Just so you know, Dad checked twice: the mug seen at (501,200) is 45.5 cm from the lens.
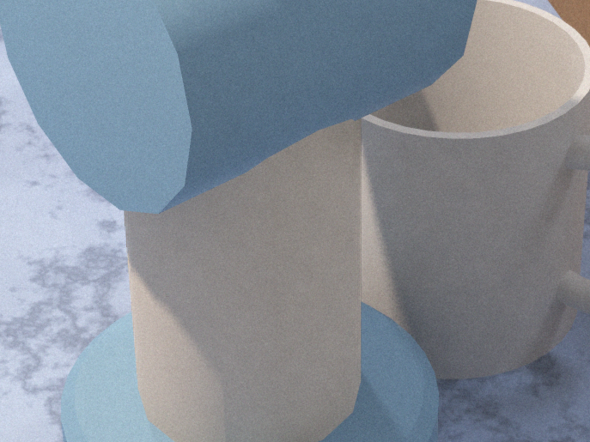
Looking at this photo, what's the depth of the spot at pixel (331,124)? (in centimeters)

38.5 centimeters from the camera.

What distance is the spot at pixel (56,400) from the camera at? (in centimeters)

It's 48 centimeters away.

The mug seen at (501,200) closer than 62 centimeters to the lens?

Yes

